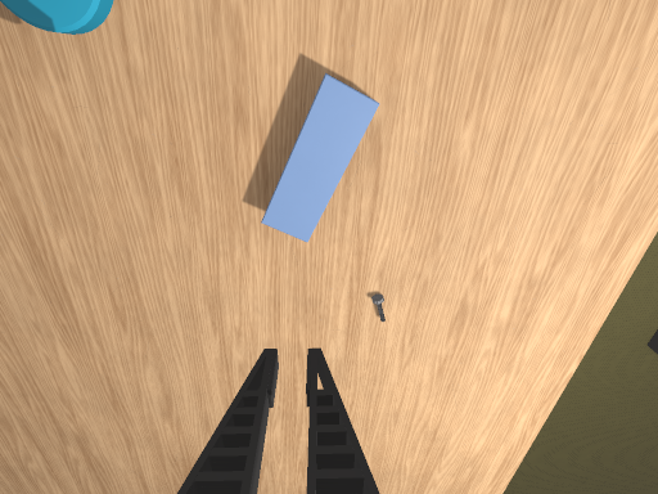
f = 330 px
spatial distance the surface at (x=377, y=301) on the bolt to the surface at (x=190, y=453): 434 mm
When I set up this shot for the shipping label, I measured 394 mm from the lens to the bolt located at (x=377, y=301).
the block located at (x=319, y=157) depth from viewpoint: 295 mm
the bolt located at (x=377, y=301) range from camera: 394 mm
